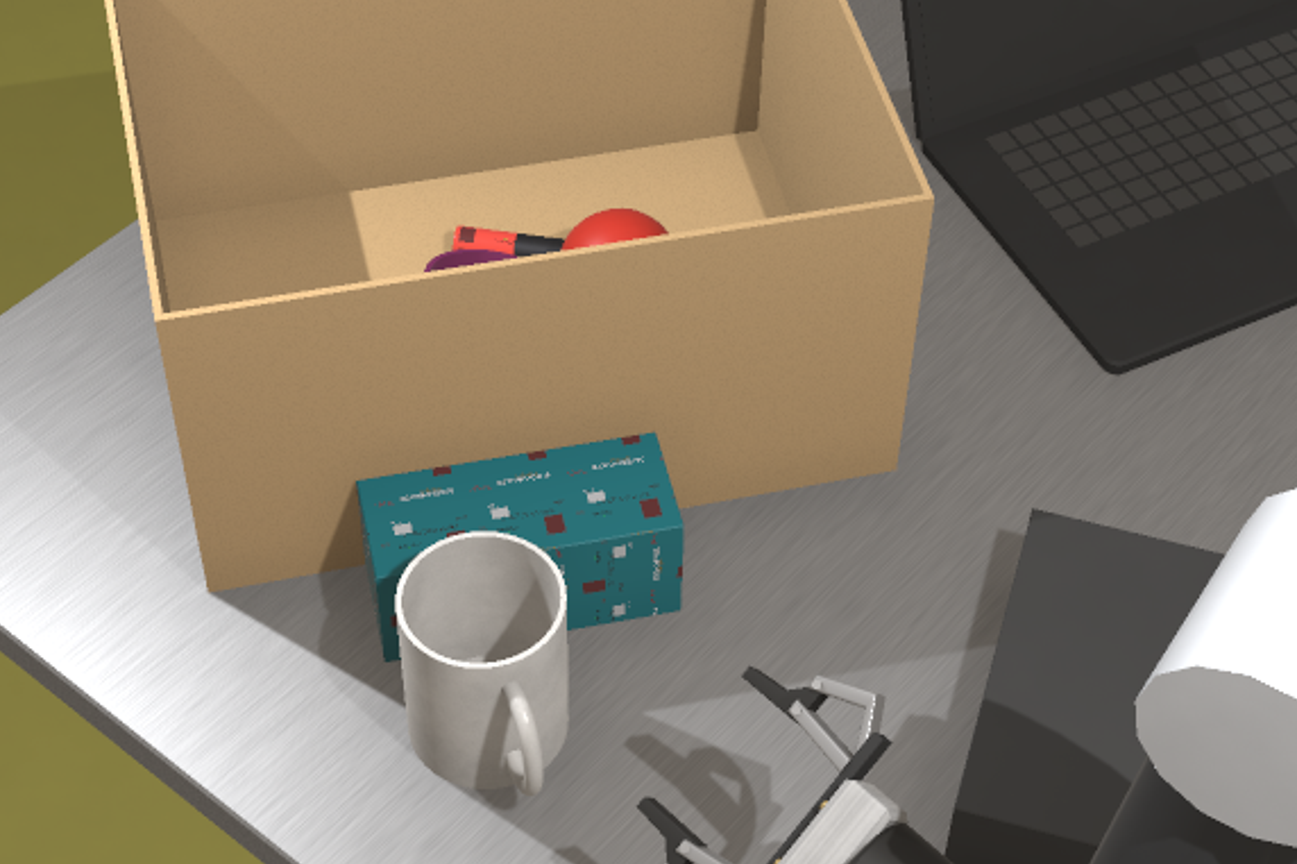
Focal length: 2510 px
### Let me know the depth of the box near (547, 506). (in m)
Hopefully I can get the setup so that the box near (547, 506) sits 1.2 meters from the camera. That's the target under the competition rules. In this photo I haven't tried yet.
1.34 meters

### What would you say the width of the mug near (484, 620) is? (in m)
0.08 meters

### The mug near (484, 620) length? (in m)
0.14 meters

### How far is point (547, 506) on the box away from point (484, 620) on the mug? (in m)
0.07 meters

